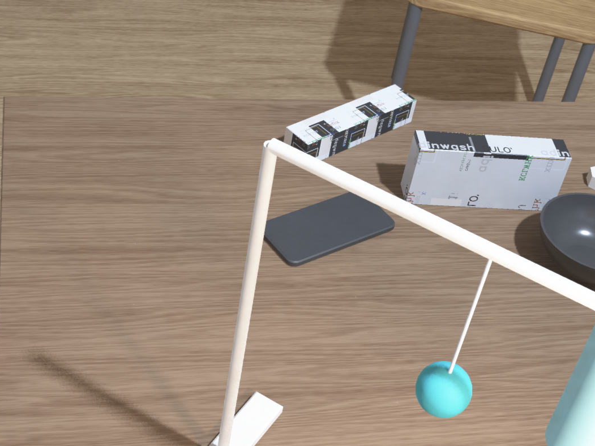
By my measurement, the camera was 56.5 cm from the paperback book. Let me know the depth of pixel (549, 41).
313.9 cm
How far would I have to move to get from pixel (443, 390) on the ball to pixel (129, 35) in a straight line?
226.5 cm
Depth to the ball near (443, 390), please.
73 cm
